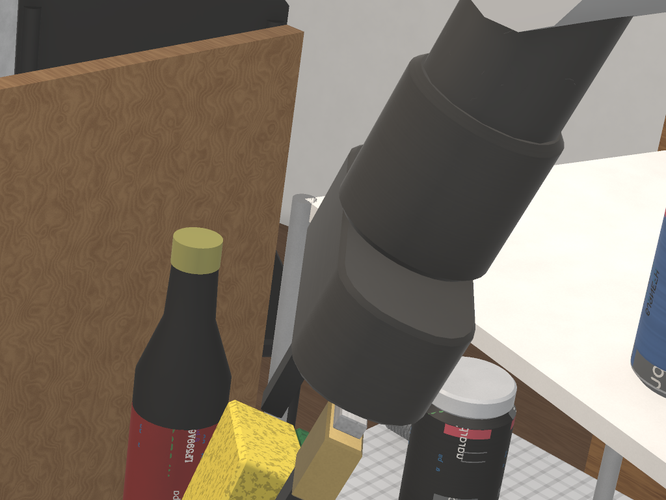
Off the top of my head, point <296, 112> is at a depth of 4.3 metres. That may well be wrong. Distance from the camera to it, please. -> 3.842 metres
